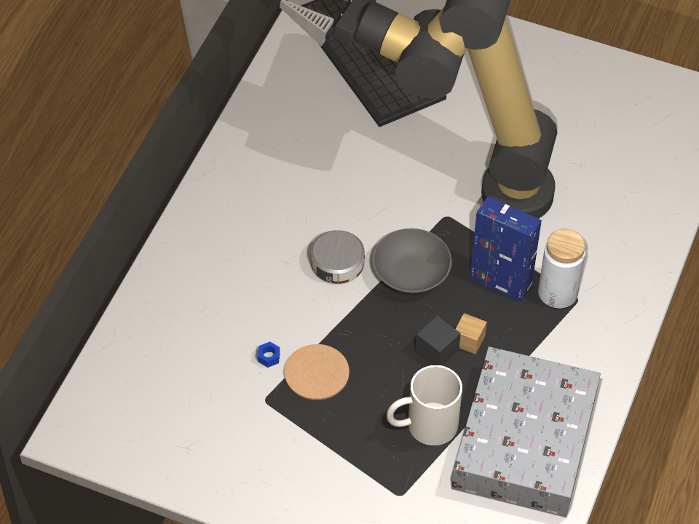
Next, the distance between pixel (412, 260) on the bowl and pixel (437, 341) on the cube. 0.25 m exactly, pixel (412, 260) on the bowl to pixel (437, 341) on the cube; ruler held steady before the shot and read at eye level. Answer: 0.25 m.
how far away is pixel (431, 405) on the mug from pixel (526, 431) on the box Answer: 0.22 m.
